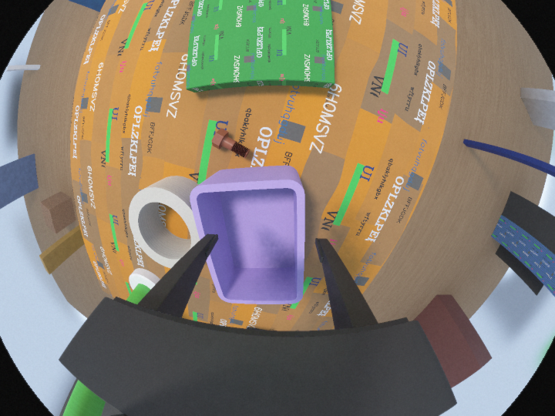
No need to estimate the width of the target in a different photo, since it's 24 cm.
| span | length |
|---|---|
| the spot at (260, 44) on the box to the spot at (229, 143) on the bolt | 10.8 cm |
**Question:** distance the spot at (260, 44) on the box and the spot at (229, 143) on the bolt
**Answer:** 10.8 cm.

